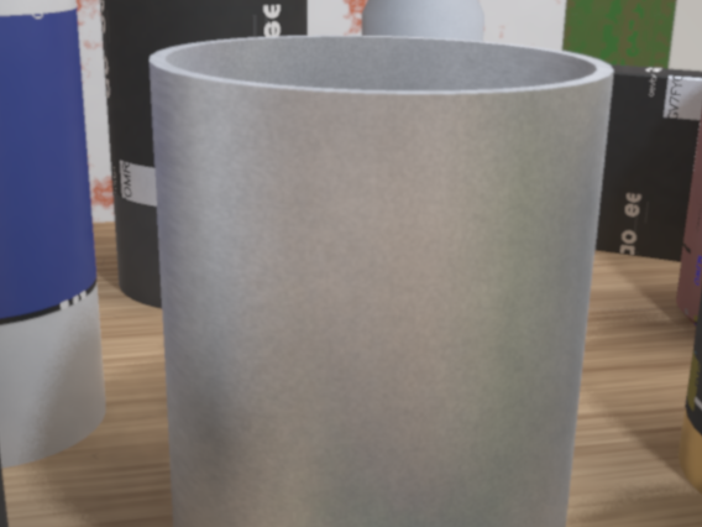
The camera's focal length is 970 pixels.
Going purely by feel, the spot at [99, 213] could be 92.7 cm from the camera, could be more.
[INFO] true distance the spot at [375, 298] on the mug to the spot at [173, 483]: 7.5 cm
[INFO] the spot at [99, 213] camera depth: 81.2 cm
